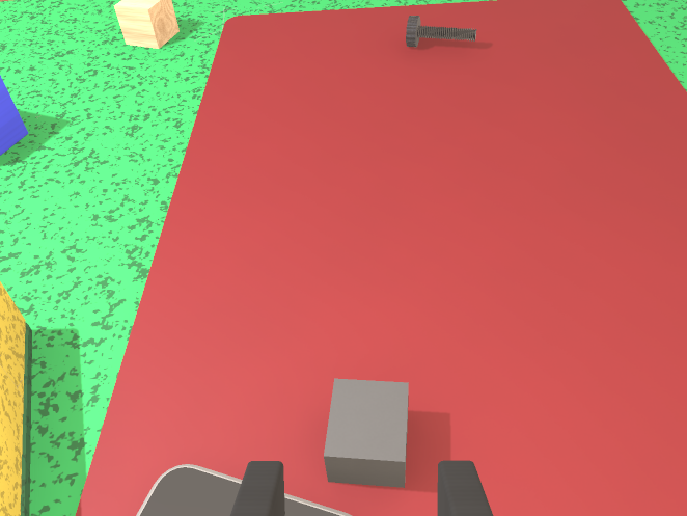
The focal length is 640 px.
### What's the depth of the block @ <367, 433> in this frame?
20.3 centimetres.

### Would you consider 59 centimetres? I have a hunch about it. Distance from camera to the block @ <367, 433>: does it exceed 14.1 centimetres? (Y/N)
Y.

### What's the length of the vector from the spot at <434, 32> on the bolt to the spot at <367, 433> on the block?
29.4 centimetres.

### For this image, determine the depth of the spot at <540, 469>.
21 centimetres.

